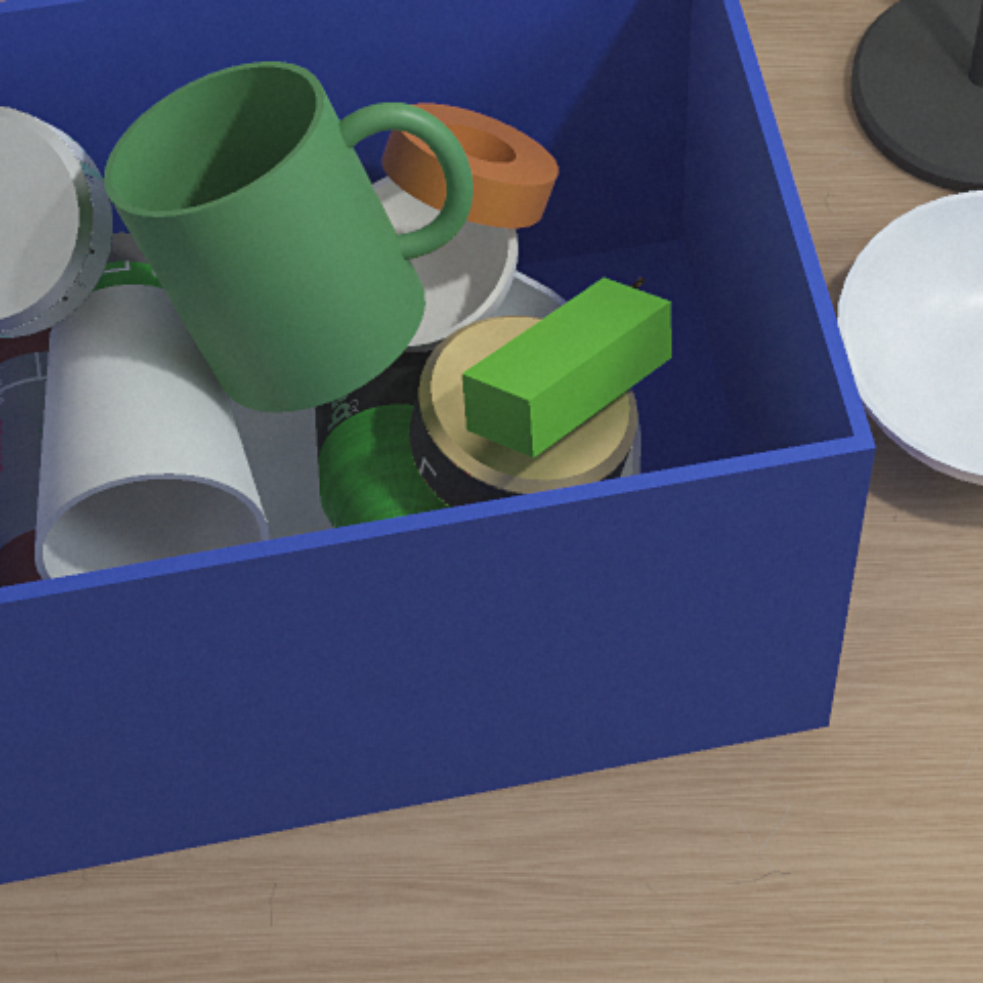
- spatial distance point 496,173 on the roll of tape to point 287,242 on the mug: 5 inches
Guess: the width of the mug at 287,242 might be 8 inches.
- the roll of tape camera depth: 40 inches
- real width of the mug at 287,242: 5 inches
